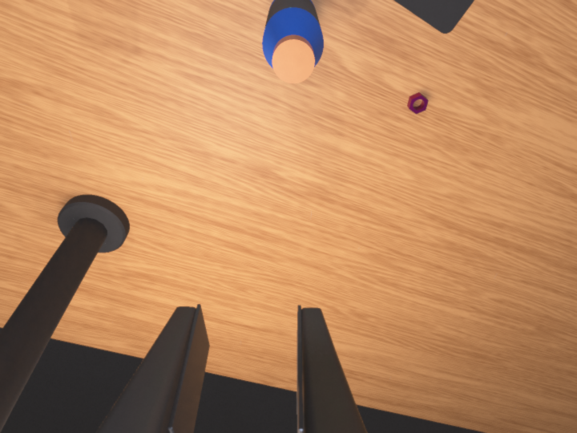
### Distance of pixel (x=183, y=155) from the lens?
490 millimeters

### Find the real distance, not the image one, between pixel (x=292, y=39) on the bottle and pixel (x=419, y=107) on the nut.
232 millimeters

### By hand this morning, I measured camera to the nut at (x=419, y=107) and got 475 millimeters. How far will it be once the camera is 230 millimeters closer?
245 millimeters

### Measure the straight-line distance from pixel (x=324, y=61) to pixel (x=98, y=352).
2094 millimeters

